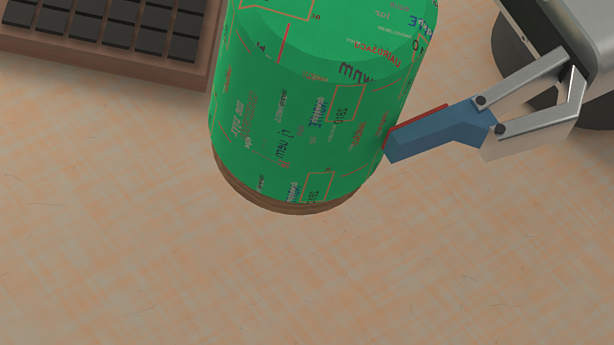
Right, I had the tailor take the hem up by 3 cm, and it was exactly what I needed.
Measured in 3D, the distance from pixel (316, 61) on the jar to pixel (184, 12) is 32 cm.
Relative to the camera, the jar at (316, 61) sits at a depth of 53 cm.
